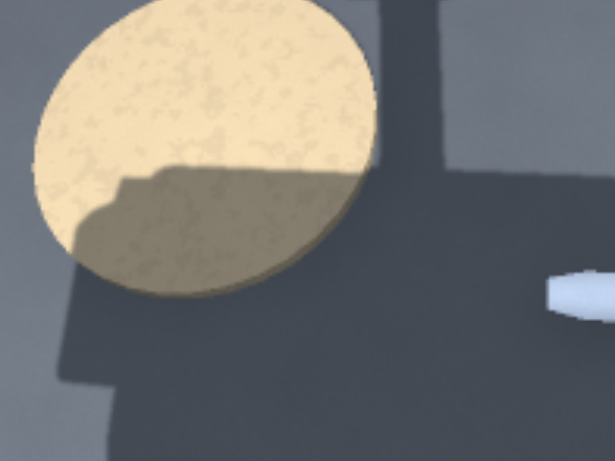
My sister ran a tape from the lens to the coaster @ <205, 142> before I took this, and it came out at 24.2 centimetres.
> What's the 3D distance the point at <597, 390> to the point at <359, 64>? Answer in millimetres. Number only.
117
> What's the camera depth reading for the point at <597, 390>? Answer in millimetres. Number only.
196
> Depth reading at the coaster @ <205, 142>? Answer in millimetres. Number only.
242
